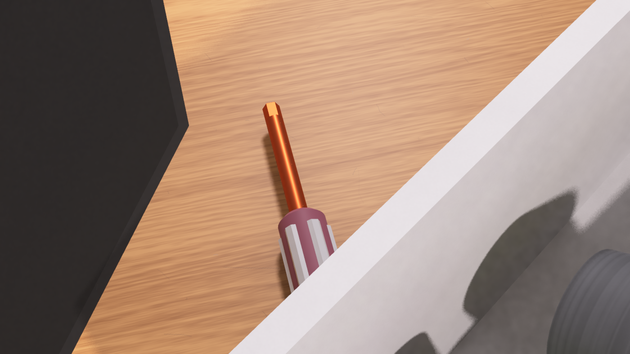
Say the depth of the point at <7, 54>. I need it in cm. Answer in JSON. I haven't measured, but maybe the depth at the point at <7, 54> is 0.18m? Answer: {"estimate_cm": 24.3}
